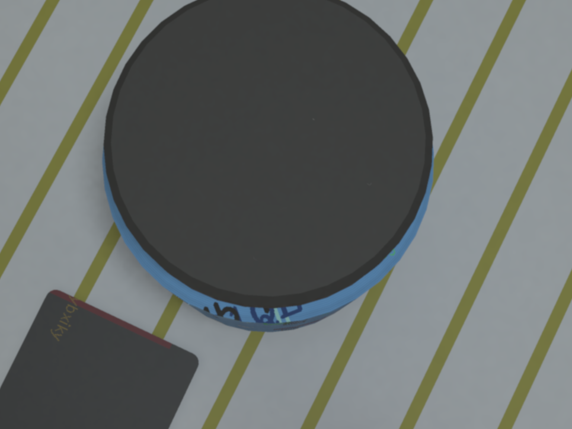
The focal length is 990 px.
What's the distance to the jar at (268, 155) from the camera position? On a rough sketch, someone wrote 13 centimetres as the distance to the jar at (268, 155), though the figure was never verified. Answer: 22.3 centimetres
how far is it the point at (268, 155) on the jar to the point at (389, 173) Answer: 2.7 centimetres
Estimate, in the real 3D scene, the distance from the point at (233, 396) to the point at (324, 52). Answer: 13.3 centimetres
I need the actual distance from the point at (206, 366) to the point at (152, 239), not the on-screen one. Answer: 10.7 centimetres
